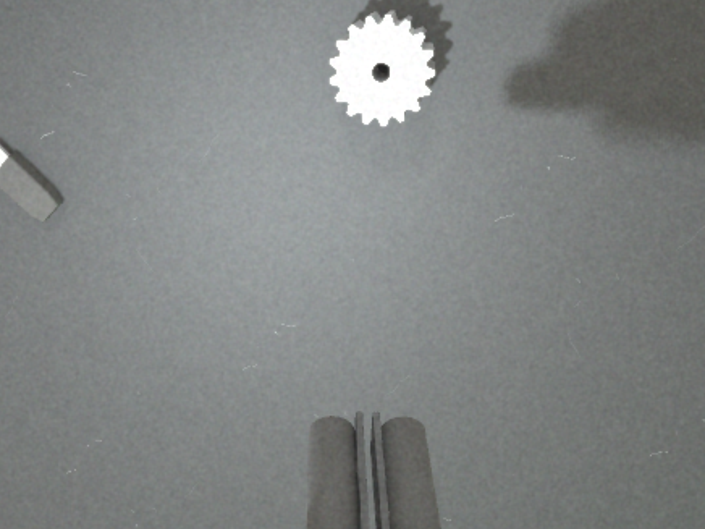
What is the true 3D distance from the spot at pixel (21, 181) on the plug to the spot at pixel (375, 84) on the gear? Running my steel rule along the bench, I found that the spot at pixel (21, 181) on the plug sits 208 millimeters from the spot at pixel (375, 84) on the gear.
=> 208 millimeters.
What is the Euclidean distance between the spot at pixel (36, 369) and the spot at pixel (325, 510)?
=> Around 350 millimeters.
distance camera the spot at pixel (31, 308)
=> Around 406 millimeters.
